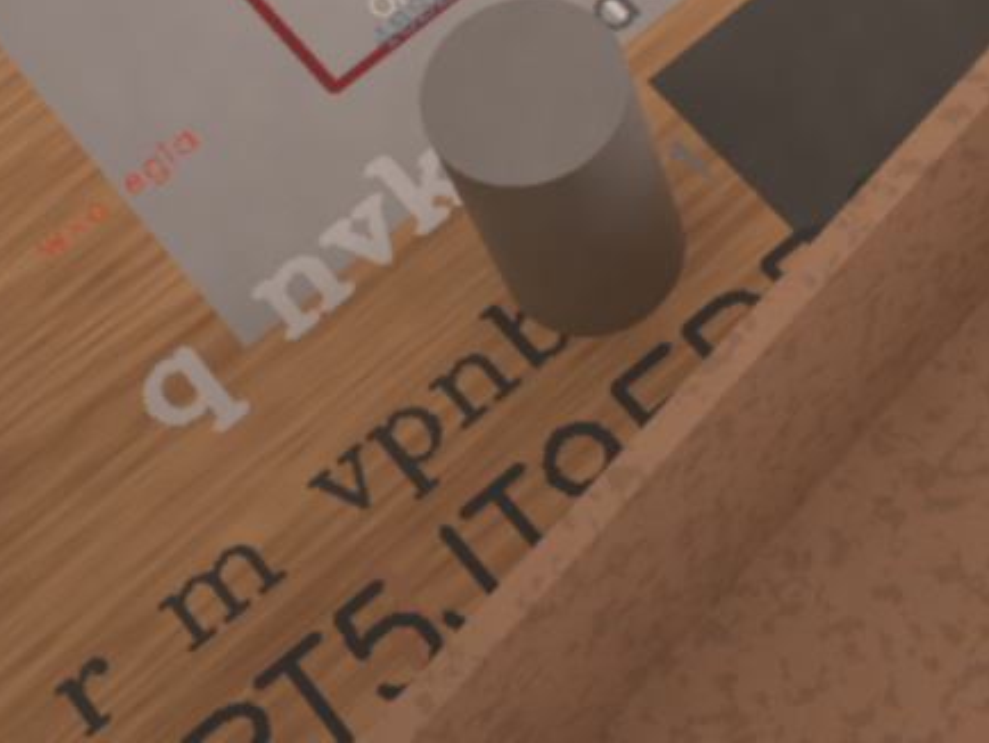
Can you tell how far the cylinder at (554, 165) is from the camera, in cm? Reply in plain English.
Measured from the camera, the cylinder at (554, 165) is 41 cm away.
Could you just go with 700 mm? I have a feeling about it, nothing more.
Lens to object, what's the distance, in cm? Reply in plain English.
The camera is separated from the cylinder at (554, 165) by 41 cm.
